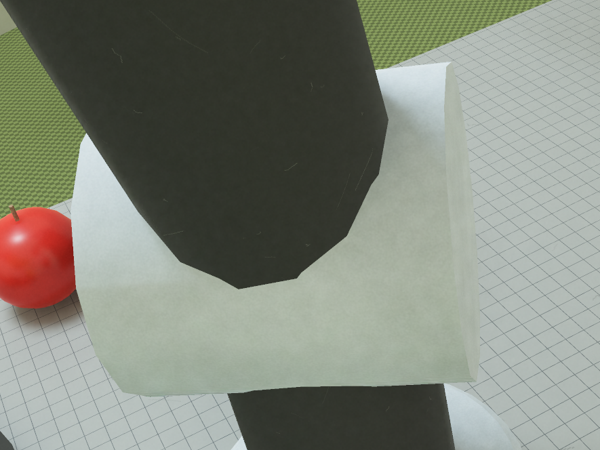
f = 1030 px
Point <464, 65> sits 0.75 metres from the camera.
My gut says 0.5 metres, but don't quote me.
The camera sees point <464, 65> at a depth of 0.75 metres.
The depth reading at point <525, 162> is 0.64 metres.
